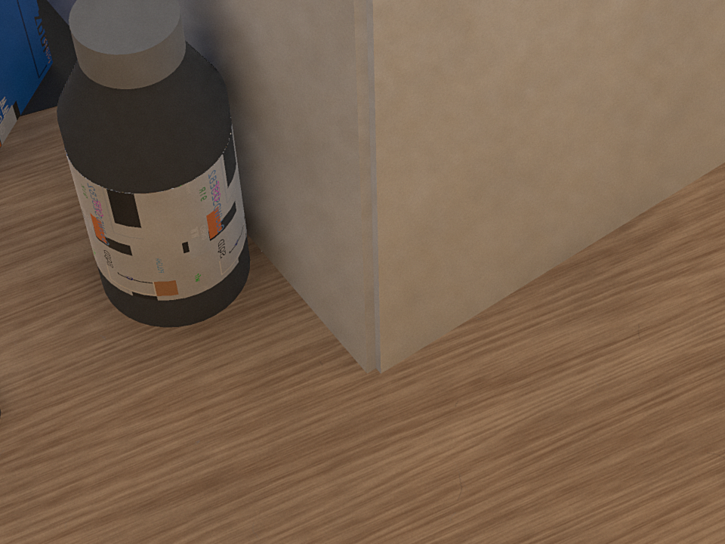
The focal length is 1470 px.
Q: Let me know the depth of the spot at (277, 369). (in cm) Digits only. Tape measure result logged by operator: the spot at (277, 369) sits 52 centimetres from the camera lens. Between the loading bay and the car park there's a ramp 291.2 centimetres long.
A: 52
